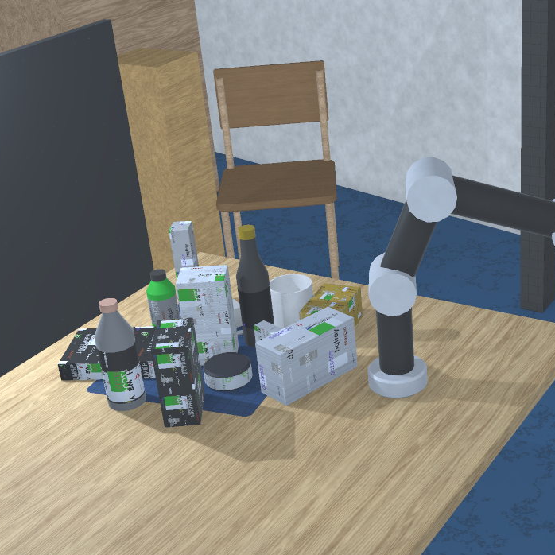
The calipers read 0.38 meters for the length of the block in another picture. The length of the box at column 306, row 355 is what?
roughly 0.18 meters

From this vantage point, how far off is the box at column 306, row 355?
roughly 1.78 meters

